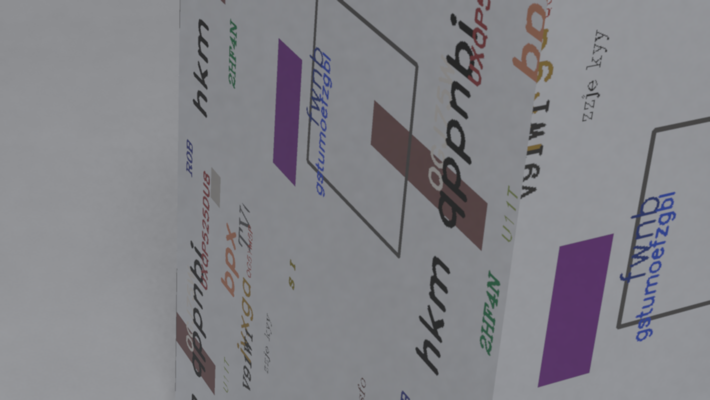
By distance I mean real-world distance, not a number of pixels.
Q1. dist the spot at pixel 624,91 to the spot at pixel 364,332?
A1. roughly 95 mm

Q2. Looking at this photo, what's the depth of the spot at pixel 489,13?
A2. roughly 276 mm

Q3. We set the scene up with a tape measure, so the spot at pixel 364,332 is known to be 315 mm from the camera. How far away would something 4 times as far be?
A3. 1260 mm

